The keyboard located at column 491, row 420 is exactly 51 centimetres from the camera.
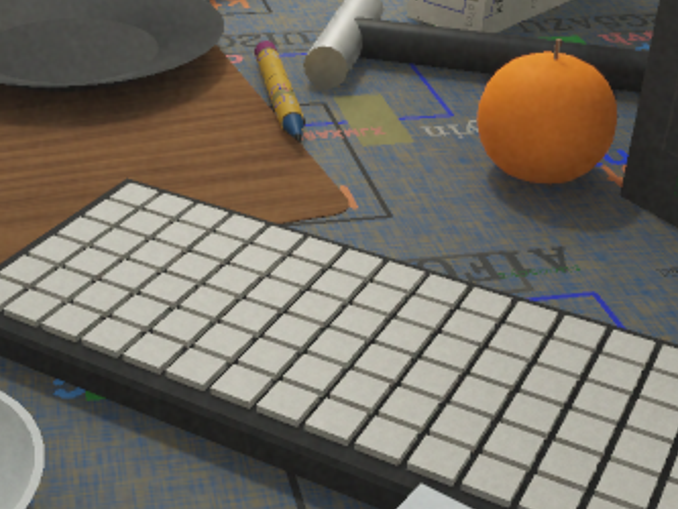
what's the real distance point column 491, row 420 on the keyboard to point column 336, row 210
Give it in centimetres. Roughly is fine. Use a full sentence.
The straight-line distance between point column 491, row 420 on the keyboard and point column 336, row 210 is 23 centimetres.
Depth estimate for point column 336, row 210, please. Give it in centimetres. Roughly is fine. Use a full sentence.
Relative to the camera, point column 336, row 210 sits at a depth of 70 centimetres.
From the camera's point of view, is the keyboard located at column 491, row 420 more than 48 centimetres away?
Yes
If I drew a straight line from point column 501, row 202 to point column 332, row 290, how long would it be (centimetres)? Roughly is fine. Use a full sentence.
Taking depth into account, point column 501, row 202 and point column 332, row 290 are 18 centimetres apart.
